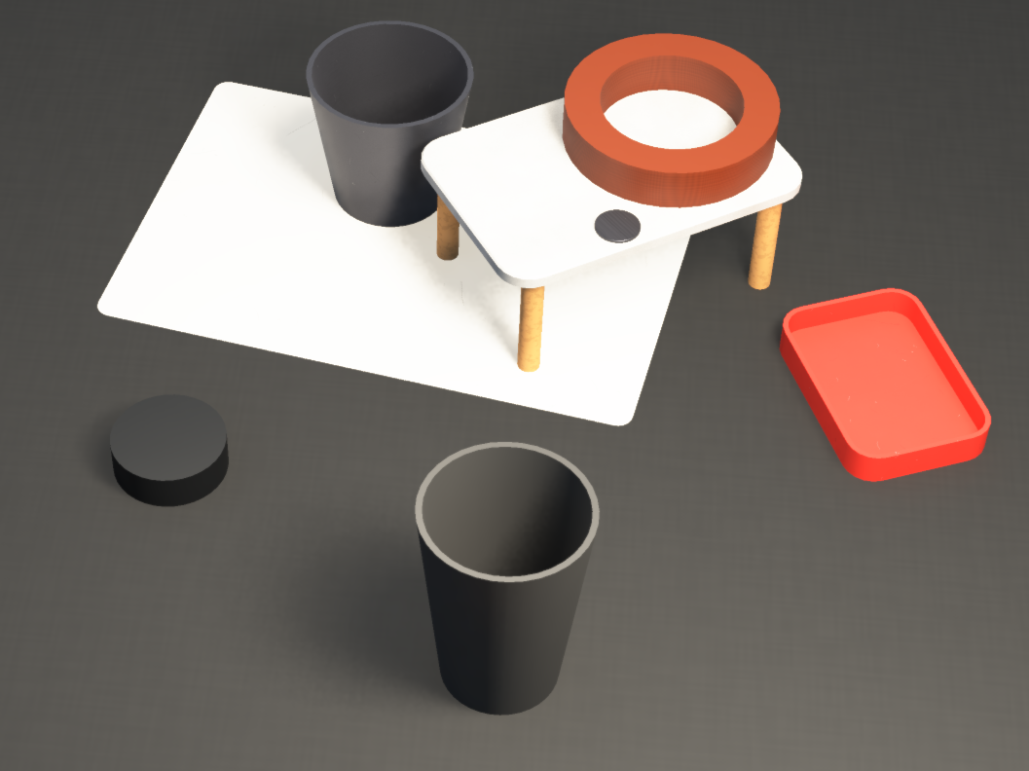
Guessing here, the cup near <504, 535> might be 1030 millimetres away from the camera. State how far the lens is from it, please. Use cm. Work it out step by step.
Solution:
Physical size ≈ 12.8 cm
Edge pixels: (458, 700), (525, 444)
Size in pixels = sqrt((525 - 458)^2 + (700 - 444)^2) = 265 px
Focal length ≈ 2460 px
Depth = focal length * physical size / size in pixels = 2460 * 12.8 / 265 = 118.8 cm
